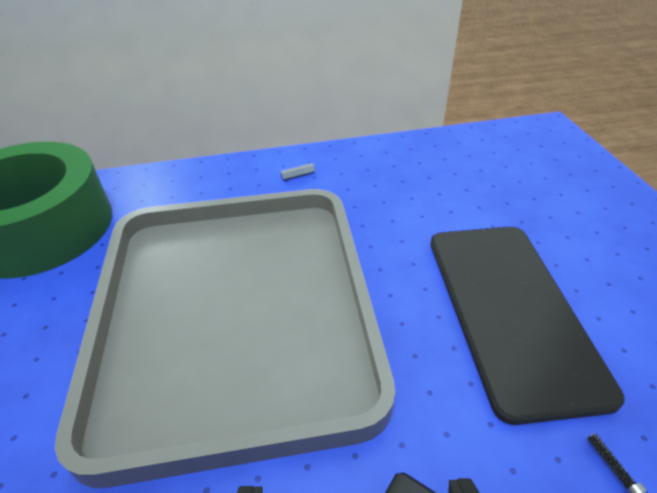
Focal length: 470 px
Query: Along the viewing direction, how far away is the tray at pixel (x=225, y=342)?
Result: approx. 30 cm
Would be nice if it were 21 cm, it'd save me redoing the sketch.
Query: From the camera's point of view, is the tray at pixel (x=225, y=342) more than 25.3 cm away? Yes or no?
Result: yes
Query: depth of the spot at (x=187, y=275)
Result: approx. 34.4 cm
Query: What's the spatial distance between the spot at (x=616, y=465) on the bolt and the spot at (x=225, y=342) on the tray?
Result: approx. 22.6 cm
